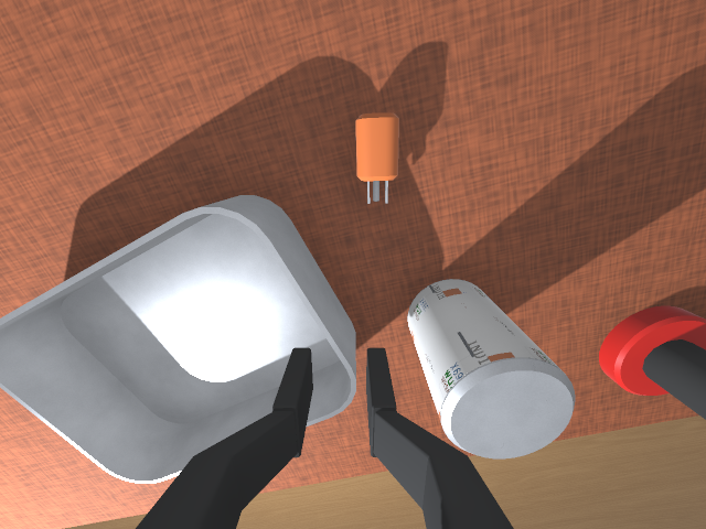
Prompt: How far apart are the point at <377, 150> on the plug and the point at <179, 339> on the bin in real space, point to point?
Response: 24.8 cm

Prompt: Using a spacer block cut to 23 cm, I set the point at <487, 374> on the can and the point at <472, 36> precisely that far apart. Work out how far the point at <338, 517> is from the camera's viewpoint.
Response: 187.7 cm

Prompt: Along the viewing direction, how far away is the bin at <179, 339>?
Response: 28.4 cm

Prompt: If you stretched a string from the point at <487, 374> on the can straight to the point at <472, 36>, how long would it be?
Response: 23 cm

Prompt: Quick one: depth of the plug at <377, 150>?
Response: 19 cm

